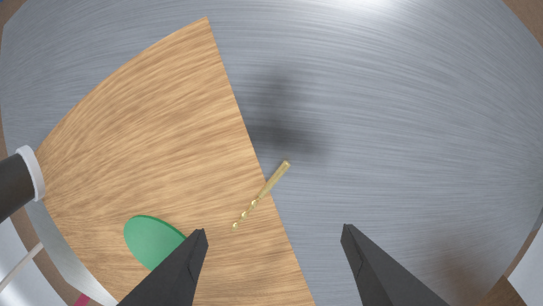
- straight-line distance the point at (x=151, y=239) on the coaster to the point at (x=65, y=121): 162 millimetres
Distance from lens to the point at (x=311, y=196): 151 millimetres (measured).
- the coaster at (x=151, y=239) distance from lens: 169 millimetres
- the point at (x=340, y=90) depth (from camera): 126 millimetres
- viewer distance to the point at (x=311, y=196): 151 millimetres
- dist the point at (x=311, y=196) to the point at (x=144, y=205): 147 millimetres
